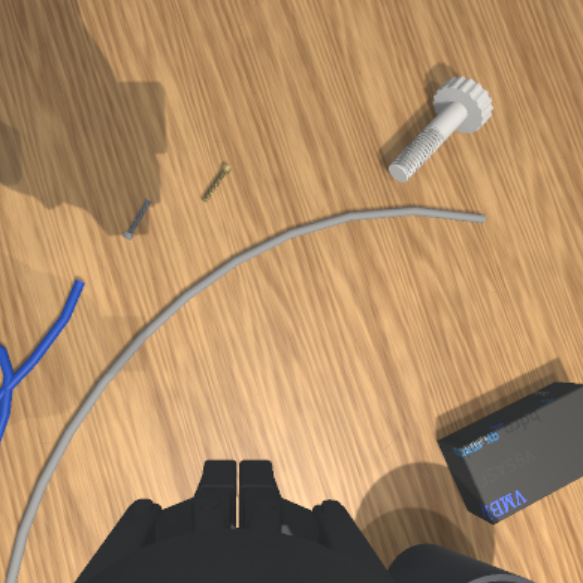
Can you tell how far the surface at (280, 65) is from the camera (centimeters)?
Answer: 36.4 cm
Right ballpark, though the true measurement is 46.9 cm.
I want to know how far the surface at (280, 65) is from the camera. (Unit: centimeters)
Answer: 46.9 cm
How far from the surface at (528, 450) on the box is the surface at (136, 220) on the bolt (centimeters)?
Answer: 35.7 cm
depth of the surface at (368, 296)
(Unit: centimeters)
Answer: 45.9 cm
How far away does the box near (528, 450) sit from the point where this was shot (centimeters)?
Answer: 42.9 cm
